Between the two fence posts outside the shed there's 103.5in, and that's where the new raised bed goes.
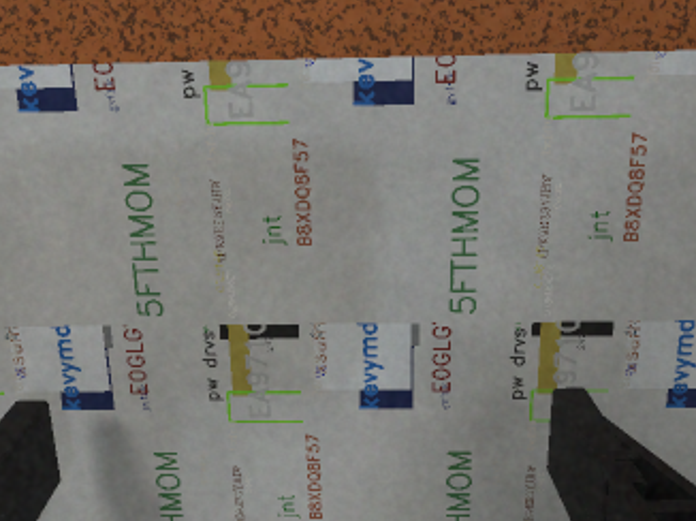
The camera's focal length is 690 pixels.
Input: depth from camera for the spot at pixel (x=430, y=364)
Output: The spot at pixel (x=430, y=364) sits about 6.6in away.
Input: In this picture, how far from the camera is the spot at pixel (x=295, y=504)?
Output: Roughly 7.2in.
